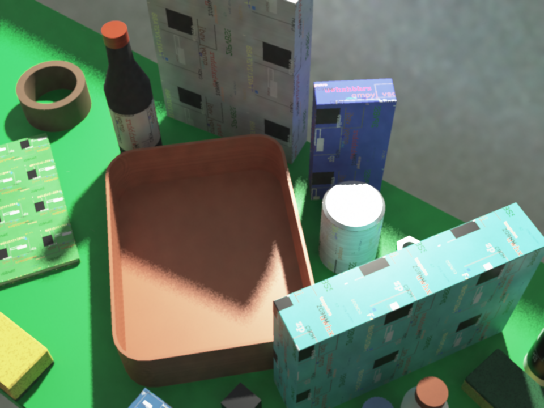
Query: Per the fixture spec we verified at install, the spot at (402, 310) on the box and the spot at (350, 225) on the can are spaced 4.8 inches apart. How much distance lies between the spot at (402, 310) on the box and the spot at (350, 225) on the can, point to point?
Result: 4.8 inches.
